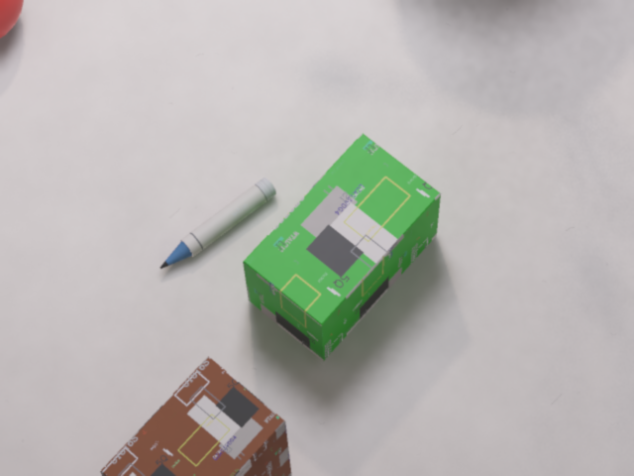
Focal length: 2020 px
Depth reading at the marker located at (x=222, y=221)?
About 1.4 meters.
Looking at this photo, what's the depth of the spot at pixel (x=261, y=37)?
About 1.5 meters.
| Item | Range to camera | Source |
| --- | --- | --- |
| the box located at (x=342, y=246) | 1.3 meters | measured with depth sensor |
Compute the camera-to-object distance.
1.3 meters.
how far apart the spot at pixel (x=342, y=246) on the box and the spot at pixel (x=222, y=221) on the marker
About 0.1 meters.
